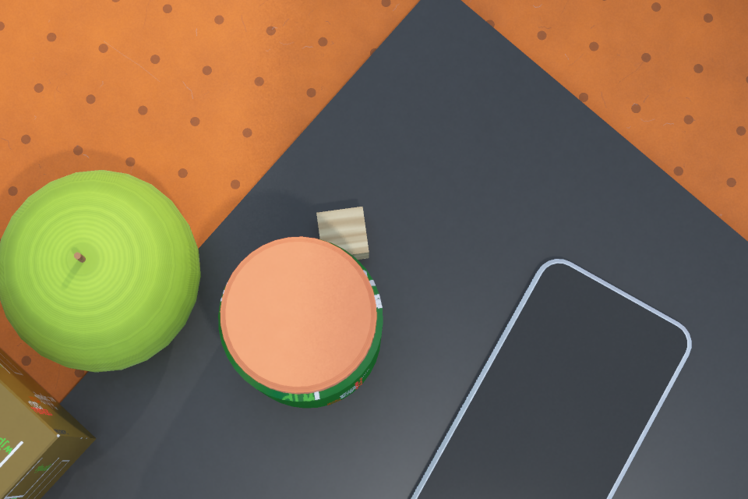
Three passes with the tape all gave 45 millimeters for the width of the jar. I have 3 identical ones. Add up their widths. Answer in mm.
135
